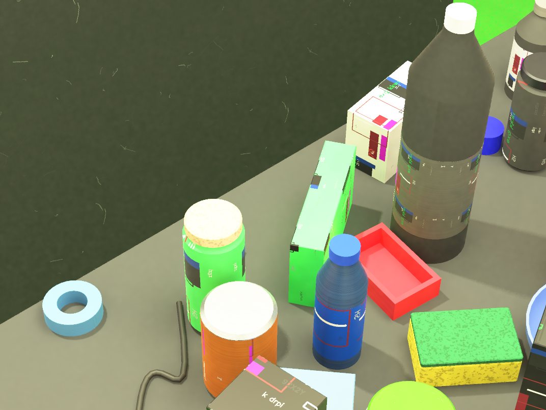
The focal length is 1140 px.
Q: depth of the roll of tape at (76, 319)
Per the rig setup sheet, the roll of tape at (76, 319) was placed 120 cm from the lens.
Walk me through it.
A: Distance from the camera = 120.0 cm (as stated)
Answer: 120.0 cm
